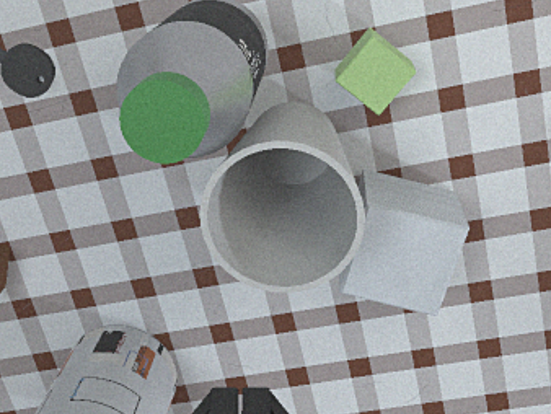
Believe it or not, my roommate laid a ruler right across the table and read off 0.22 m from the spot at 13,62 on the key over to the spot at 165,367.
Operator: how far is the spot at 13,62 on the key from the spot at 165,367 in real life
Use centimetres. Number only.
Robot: 22
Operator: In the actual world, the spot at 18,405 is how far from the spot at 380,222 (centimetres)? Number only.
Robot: 31.5
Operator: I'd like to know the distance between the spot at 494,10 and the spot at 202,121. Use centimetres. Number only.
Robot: 21.1
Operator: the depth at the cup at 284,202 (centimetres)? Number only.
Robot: 45.6
